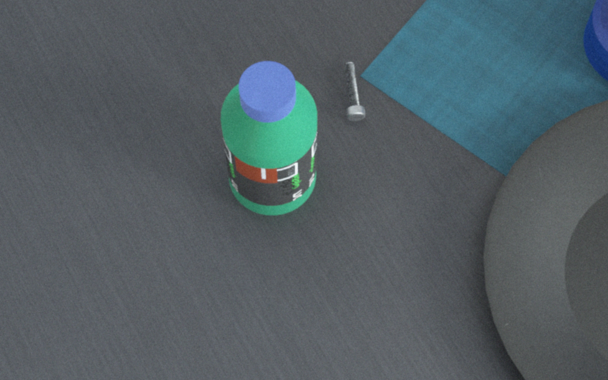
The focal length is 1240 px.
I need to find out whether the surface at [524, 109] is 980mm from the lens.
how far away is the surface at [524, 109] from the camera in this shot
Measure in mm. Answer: 770mm
